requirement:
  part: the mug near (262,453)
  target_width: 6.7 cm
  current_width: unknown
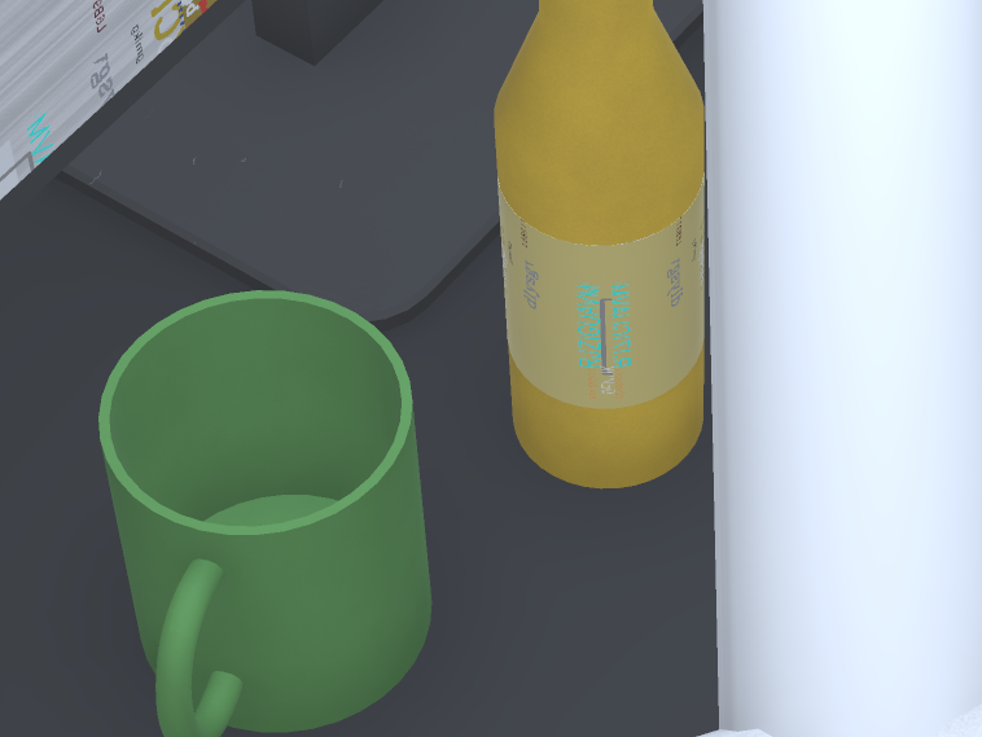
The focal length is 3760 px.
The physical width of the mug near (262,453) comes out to 8.5 cm.
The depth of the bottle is 105.8 cm.
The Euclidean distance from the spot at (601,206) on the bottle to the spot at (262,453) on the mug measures 14.9 cm.
